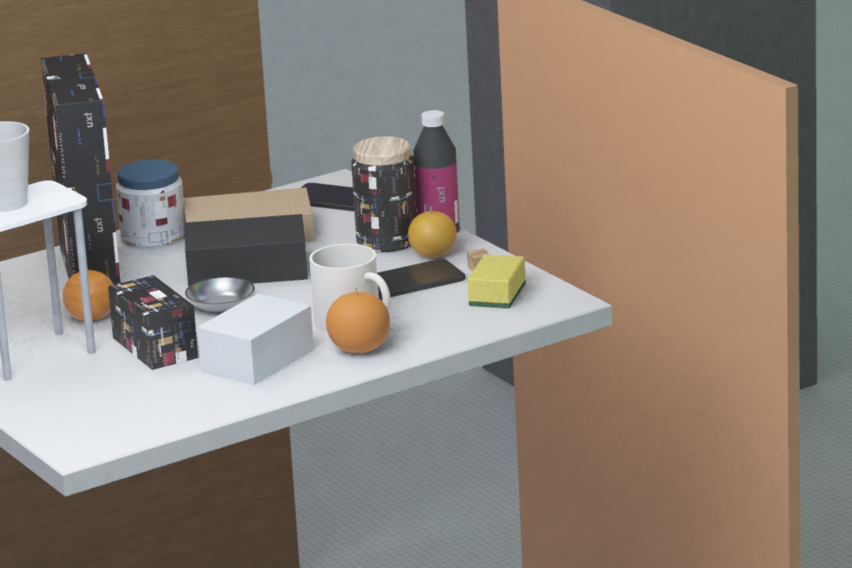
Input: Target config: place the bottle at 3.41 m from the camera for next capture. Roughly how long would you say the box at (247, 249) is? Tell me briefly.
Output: close to 0.16 m
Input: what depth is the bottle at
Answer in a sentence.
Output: It's 4.26 m away.
